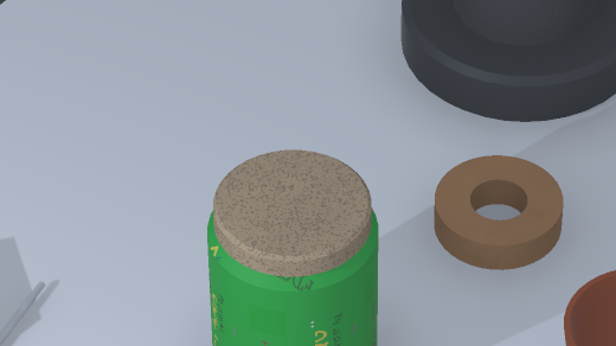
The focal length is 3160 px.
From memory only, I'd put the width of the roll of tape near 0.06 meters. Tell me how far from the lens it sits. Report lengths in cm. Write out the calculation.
Physical size: about 7.0 cm
Endpoints: (435, 212), (562, 212)
Size in the image = 562 - 435 = 127 px
Distance = focal length * physical size / size in the image = 3160 * 7.0 / 127 = 174.2 cm
